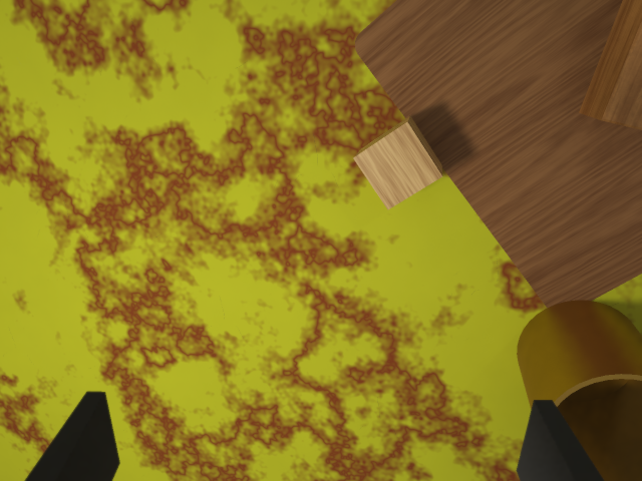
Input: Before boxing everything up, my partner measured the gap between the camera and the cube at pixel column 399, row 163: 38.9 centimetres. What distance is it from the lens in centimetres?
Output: 38.9 cm.
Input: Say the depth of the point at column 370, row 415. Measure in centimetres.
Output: 52.3 cm.
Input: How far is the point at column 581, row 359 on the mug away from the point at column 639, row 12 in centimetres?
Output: 23 cm.
